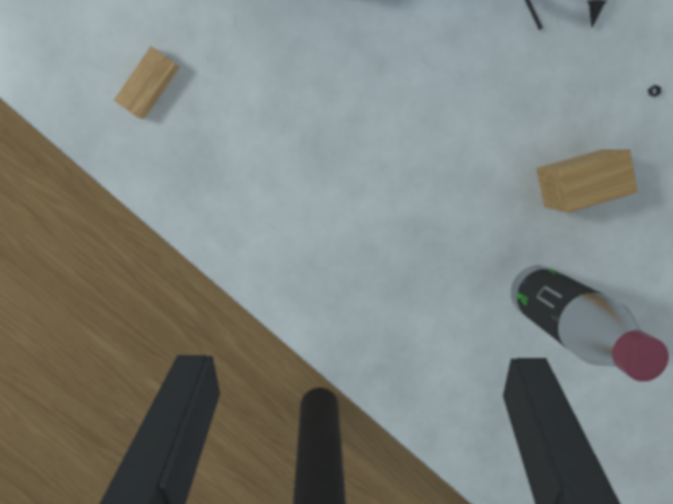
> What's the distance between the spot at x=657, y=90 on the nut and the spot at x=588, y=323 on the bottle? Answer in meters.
0.243 m
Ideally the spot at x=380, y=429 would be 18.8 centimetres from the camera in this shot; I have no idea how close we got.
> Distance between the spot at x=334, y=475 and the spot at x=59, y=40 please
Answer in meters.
0.753 m
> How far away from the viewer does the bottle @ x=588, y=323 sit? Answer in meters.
0.346 m
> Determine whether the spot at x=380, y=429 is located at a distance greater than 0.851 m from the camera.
Yes
